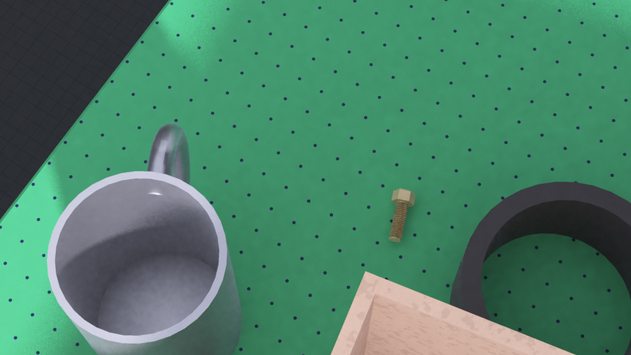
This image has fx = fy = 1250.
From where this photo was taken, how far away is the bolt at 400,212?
Approximately 585 mm.
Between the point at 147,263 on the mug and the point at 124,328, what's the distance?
That's roughly 32 mm.
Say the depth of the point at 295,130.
607 mm or so.
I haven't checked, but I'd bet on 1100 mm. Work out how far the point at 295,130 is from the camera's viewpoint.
Approximately 607 mm.
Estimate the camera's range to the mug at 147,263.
Looks like 580 mm.
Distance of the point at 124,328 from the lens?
I'd estimate 569 mm.
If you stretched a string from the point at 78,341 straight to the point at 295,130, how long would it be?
Somewhere around 143 mm.
